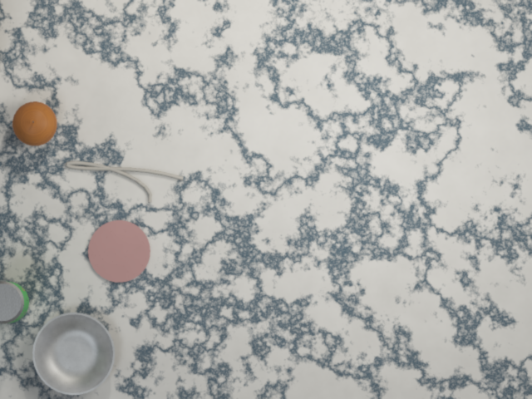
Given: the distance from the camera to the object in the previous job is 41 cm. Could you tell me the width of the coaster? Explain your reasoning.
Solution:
Distance from the camera ≈ 362.6 cm
Endpoints: (97, 273), (141, 229)
Apparent size = √((141 − 97)² + (273 − 229)²) = 62 px
Focal length ≈ 2260 px
True size = distance from the camera × apparent size / focal length = 362.6 × 62 / 2260 = 9.9 cm
